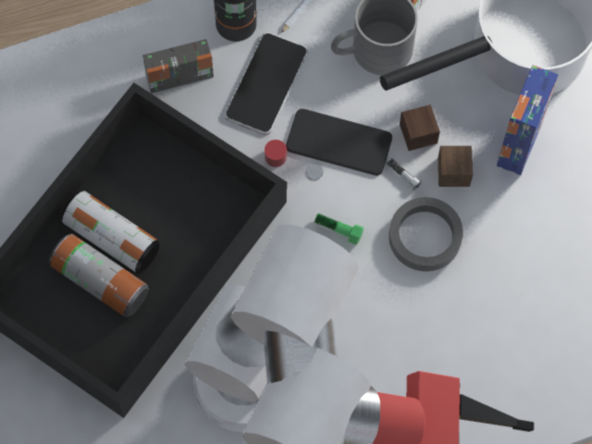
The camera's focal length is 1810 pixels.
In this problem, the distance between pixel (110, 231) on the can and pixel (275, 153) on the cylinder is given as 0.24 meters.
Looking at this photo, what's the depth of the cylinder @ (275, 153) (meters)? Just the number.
2.34
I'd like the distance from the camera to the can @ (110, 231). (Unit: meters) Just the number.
2.27
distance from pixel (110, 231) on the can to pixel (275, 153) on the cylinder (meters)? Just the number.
0.24
